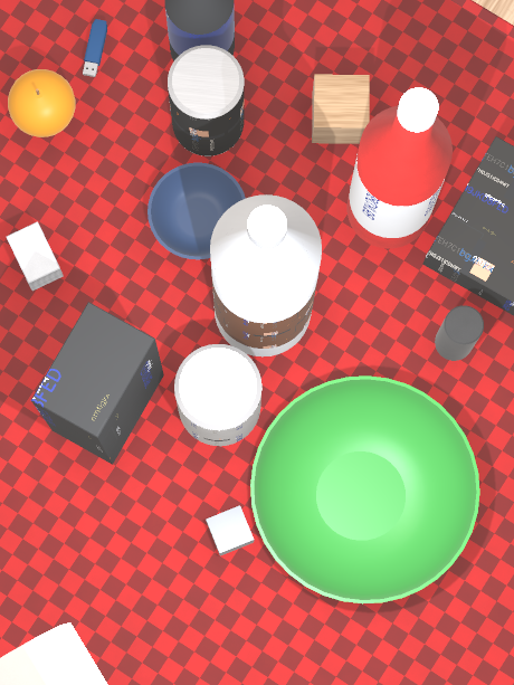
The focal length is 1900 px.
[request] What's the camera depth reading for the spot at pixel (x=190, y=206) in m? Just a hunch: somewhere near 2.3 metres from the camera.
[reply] 1.74
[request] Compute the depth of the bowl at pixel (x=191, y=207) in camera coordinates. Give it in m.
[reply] 1.74
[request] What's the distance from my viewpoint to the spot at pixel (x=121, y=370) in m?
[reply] 1.53
